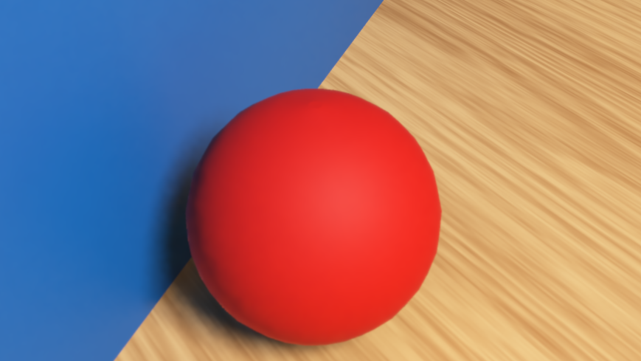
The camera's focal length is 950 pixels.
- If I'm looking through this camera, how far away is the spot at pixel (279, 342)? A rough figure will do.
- approx. 8 in
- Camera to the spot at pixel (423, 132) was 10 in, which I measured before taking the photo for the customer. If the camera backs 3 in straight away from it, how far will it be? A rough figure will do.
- 13 in
